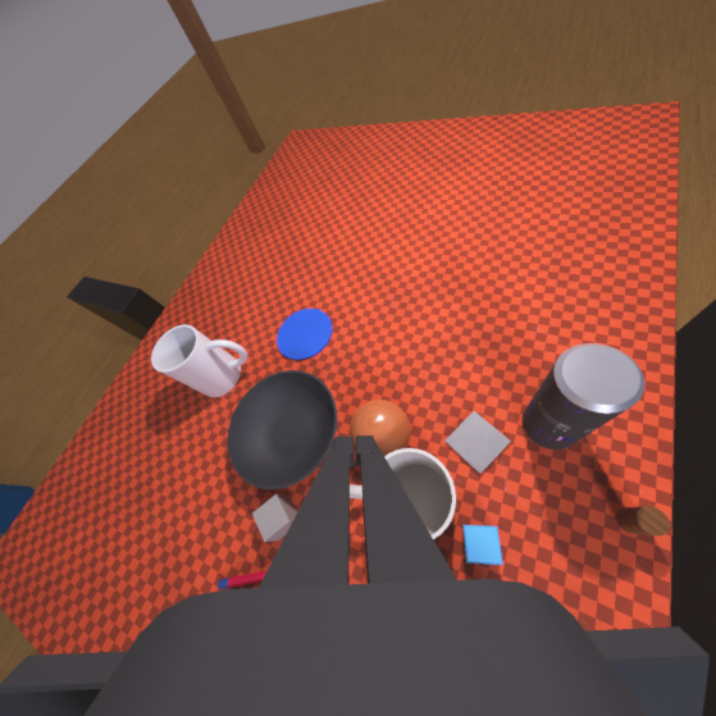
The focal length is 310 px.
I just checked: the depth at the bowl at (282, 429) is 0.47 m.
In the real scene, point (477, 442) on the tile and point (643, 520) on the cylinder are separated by 0.16 m, point to point.
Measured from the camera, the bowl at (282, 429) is 0.47 m away.
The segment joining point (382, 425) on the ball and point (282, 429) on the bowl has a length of 0.183 m.
